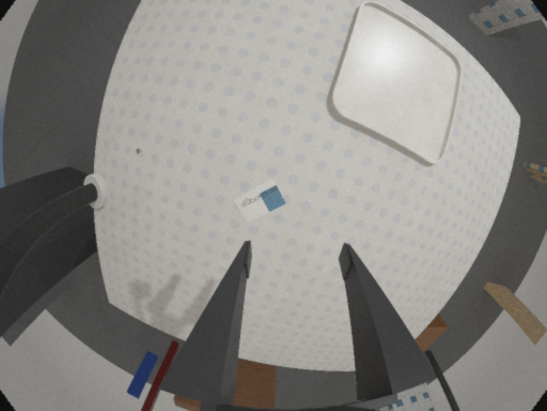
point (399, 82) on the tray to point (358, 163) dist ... 19 cm
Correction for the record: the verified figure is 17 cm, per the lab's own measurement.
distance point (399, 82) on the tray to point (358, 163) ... 17 cm
